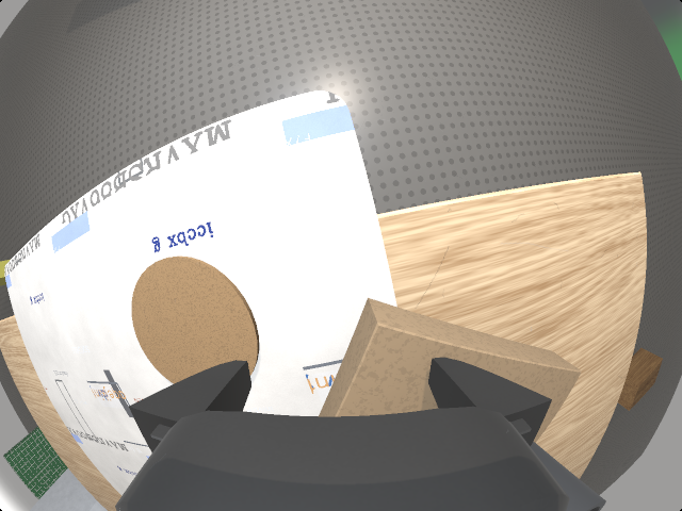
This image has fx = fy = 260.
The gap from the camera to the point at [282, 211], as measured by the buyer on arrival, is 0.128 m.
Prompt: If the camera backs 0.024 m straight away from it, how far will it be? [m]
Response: 0.152 m

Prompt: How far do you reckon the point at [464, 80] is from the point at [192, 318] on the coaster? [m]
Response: 0.965 m

